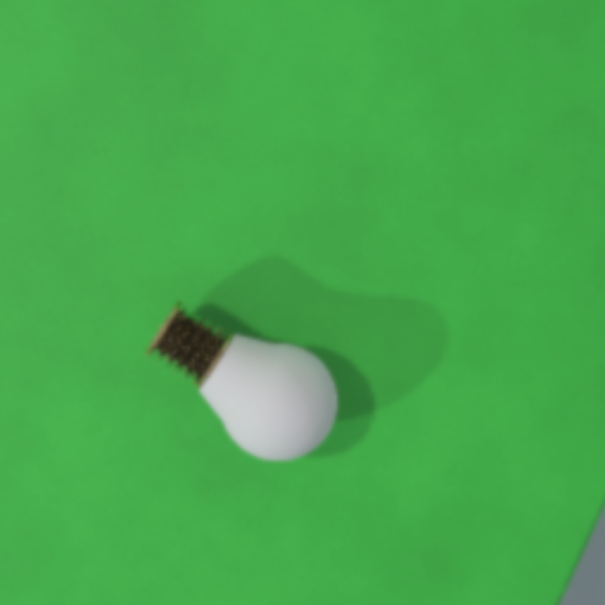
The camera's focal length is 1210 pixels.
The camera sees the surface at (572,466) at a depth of 330 millimetres.
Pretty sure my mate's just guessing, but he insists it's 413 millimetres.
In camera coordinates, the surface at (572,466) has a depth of 330 millimetres.
